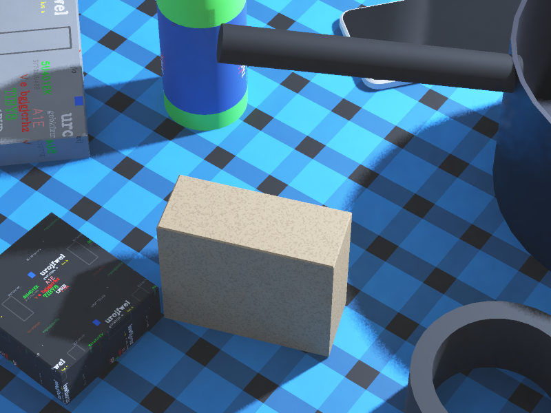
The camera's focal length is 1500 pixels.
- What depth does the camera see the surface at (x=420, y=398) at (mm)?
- 781 millimeters
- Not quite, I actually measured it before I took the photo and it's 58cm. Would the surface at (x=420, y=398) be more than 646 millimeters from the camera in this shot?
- No
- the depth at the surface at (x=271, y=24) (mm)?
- 764 millimeters
